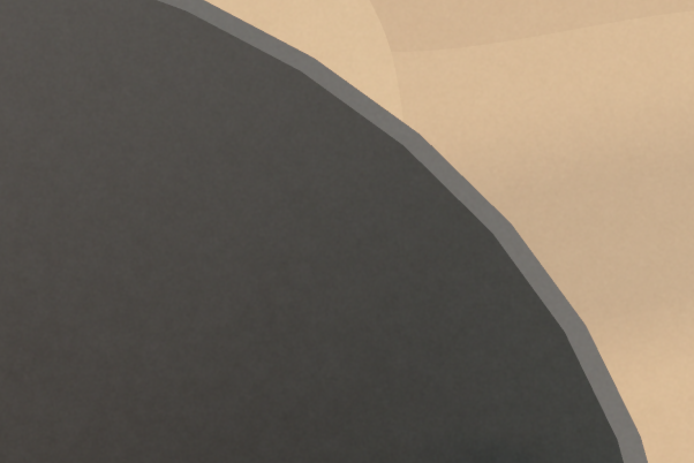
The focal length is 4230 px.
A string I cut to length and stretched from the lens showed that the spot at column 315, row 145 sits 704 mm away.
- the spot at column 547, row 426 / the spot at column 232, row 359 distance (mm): 89
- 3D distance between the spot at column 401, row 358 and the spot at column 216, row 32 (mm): 65
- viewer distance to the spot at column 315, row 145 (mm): 704
